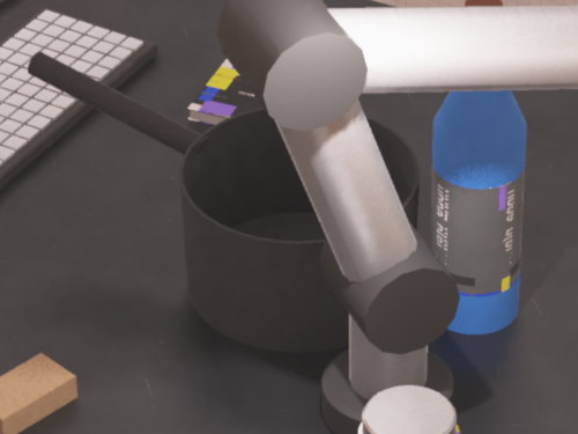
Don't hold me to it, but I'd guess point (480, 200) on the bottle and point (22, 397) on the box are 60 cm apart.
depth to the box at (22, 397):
228 cm
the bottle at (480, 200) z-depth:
229 cm
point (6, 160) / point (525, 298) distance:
49 cm
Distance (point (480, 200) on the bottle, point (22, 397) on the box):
40 cm
